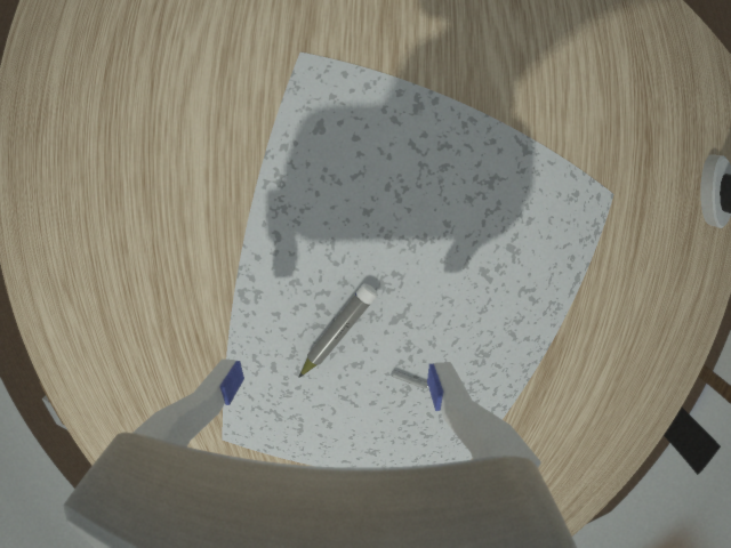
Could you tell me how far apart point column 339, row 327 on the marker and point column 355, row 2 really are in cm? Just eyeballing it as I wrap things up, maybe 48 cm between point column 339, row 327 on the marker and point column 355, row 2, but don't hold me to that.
21.9 centimetres
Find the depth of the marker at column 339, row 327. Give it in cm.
19.4 centimetres
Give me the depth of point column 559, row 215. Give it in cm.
18.6 centimetres
